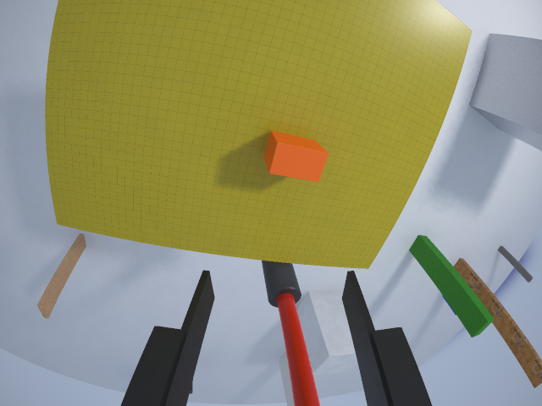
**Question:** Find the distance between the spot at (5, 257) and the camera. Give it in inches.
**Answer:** 53.6

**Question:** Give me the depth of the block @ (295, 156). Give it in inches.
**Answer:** 15.6

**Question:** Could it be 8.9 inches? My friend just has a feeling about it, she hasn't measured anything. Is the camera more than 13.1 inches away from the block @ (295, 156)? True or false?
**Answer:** true

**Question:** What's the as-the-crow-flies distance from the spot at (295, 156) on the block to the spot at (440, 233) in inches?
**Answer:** 81.5

